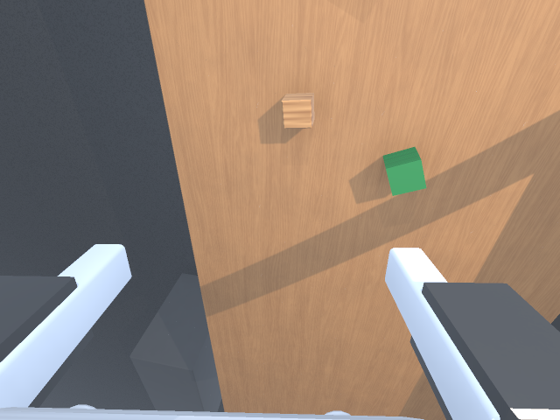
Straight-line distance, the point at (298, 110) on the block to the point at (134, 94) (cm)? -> About 116.4 cm
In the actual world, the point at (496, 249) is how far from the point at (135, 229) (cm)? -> About 169.7 cm
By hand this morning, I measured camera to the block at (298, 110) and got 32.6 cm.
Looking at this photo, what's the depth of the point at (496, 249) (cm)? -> About 41.6 cm
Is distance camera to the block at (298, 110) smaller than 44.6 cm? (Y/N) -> Y
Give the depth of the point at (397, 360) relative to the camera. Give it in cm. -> About 59.8 cm
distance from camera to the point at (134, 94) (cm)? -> About 123.5 cm
